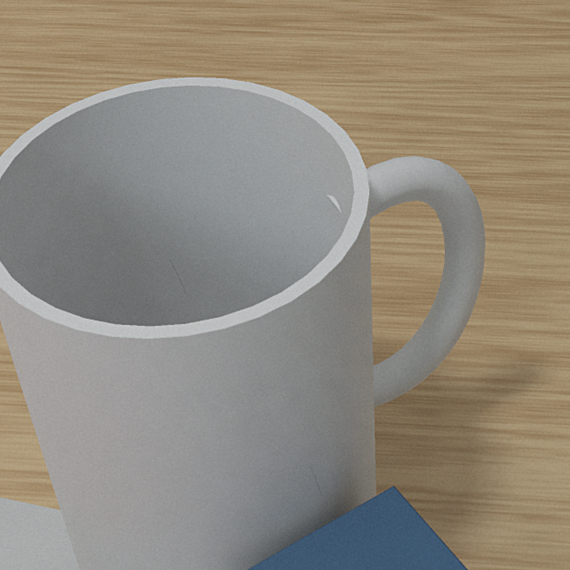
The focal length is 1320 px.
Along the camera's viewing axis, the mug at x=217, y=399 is 250 mm out.
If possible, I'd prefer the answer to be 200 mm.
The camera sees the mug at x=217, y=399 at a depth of 250 mm.
